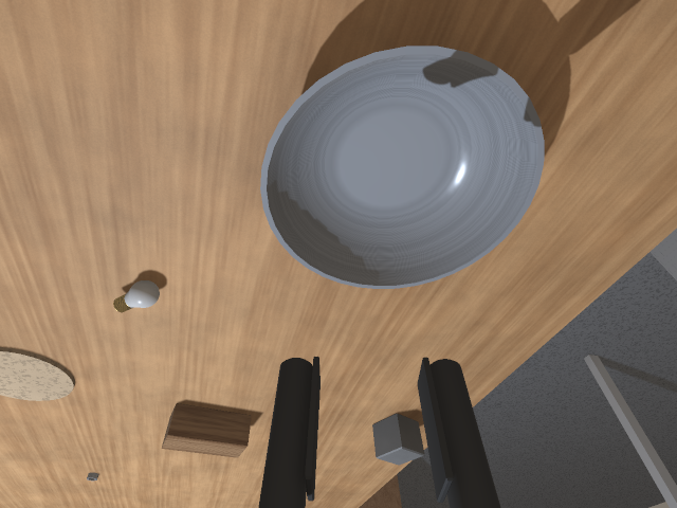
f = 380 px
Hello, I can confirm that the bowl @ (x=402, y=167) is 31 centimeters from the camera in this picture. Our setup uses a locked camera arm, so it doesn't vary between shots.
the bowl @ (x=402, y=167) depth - 31 centimeters
